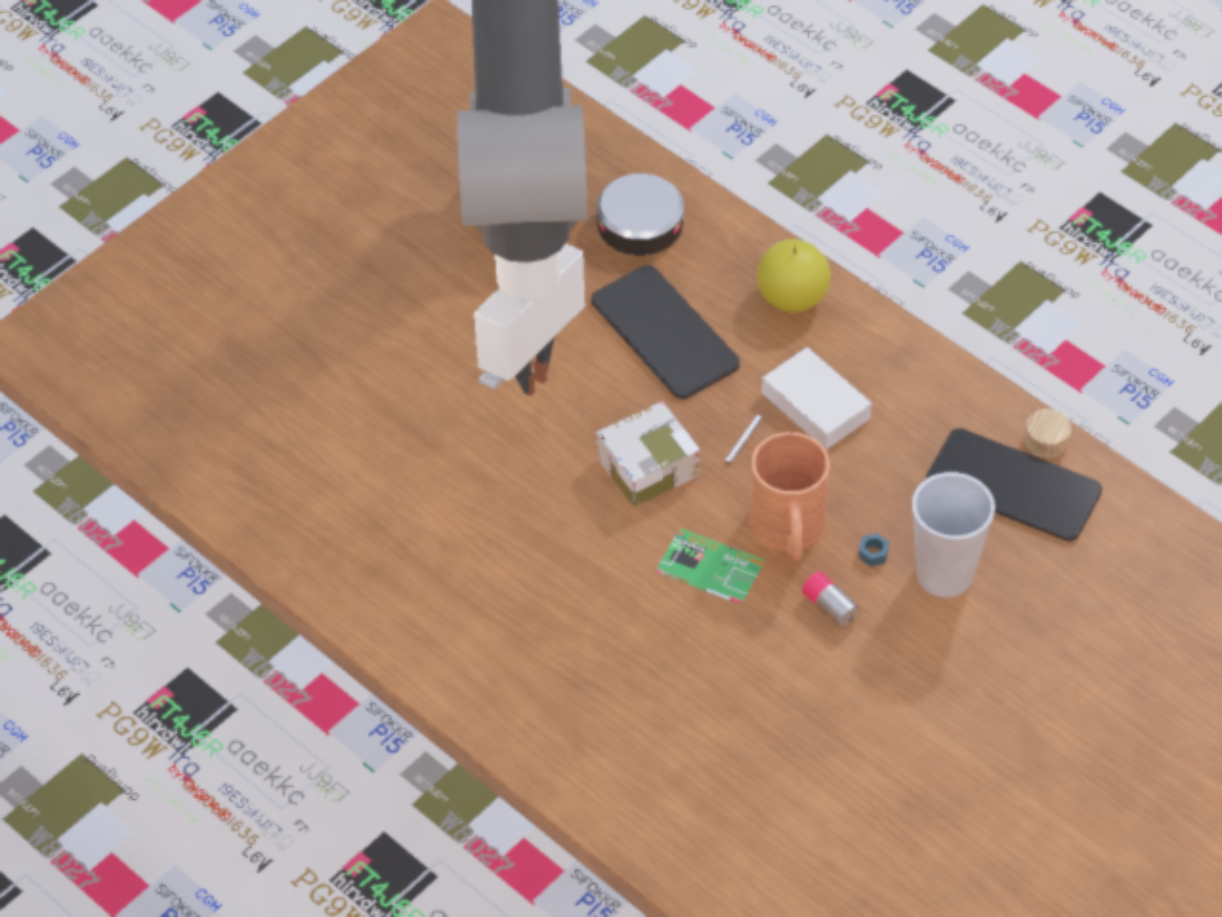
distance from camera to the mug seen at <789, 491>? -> 2.9 m.
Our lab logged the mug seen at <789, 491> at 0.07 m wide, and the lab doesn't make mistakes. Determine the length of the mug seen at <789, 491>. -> 0.12 m.
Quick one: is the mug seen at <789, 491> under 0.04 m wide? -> No.
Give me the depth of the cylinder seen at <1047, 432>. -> 3.15 m.
